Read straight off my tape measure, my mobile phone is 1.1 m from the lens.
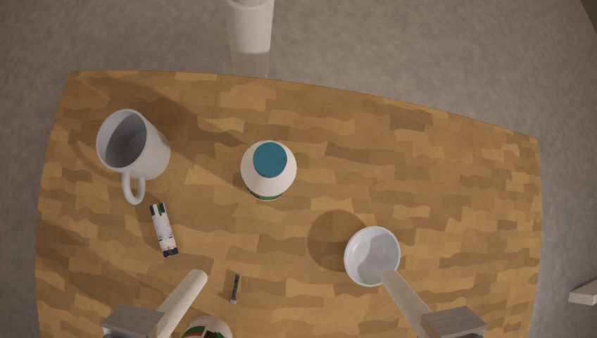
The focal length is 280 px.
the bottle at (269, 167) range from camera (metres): 0.24
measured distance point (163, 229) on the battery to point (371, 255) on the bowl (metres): 0.28
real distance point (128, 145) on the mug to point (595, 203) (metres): 2.88
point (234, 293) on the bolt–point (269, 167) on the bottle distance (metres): 0.2
